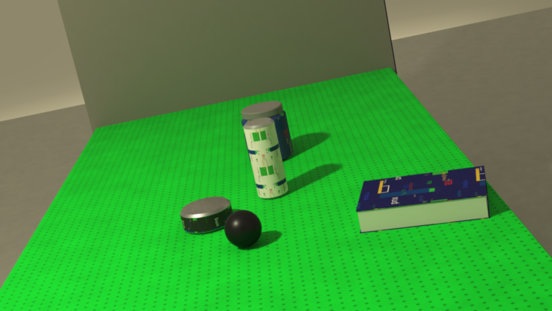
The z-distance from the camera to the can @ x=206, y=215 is 1.47 metres.
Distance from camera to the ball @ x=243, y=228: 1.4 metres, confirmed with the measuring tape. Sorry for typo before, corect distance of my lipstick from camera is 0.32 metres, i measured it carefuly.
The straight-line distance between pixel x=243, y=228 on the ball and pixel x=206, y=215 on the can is 0.13 metres.
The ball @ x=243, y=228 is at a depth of 1.4 metres.
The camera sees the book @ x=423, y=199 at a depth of 1.37 metres.
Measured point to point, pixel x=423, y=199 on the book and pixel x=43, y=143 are 4.26 metres apart.
